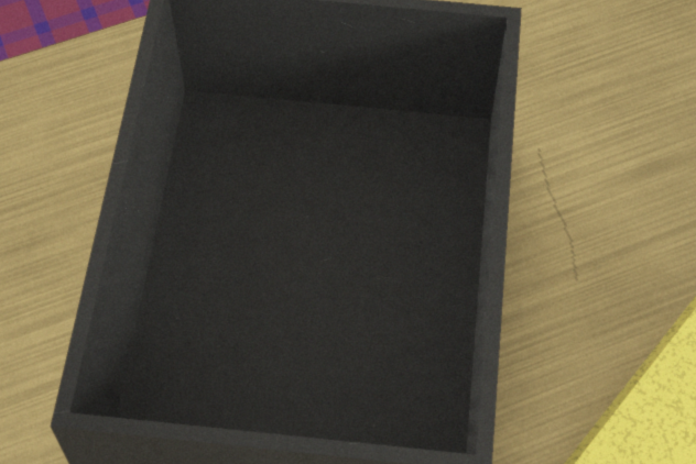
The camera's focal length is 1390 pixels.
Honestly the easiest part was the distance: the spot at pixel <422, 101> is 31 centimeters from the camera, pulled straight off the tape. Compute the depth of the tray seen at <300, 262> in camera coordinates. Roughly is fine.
29 centimeters
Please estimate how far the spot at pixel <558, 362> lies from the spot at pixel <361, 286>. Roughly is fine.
4 centimeters
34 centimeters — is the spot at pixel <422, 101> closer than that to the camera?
yes
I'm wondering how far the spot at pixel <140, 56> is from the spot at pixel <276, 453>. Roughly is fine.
9 centimeters
